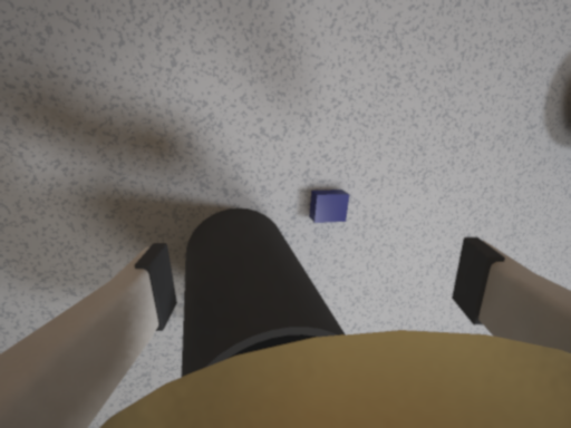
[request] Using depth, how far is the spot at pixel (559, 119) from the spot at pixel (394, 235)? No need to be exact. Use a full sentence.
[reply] Measured in 3D, the distance from the spot at pixel (559, 119) to the spot at pixel (394, 235) is 16 cm.
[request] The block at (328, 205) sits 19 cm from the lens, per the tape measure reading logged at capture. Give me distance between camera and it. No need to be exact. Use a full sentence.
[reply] Relative to the camera, the block at (328, 205) sits at a depth of 19 cm.
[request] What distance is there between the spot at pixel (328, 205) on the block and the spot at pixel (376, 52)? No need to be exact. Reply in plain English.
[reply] Straight-line distance, the spot at pixel (328, 205) on the block to the spot at pixel (376, 52): 9 cm.
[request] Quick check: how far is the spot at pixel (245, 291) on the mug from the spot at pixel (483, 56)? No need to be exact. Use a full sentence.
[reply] A straight line from the spot at pixel (245, 291) on the mug to the spot at pixel (483, 56) would be 20 cm long.
